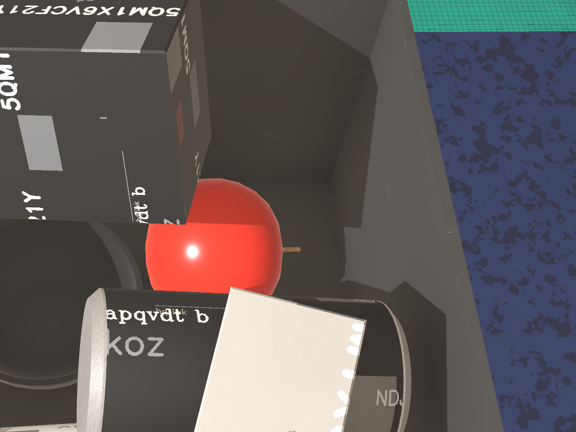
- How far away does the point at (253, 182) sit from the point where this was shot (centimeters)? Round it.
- around 57cm
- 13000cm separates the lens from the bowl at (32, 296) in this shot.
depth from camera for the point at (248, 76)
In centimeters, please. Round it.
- around 48cm
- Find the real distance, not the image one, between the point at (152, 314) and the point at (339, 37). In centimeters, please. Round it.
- around 18cm
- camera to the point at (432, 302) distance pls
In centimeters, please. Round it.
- around 39cm
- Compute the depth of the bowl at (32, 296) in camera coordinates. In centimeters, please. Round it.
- About 51cm, going by the photo. Is 13000cm a typo?
